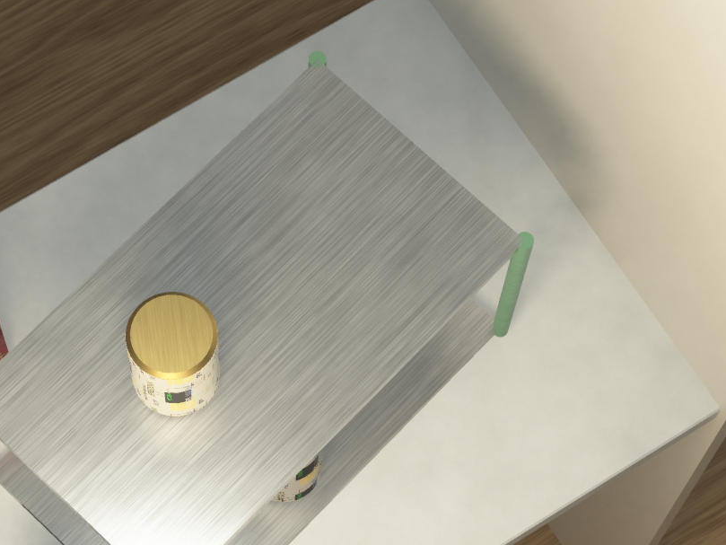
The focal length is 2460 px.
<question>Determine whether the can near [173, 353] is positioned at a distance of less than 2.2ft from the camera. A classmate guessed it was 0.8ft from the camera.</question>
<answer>No</answer>
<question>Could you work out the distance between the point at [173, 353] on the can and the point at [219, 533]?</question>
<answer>0.5ft</answer>
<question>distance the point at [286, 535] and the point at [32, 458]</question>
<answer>1ft</answer>
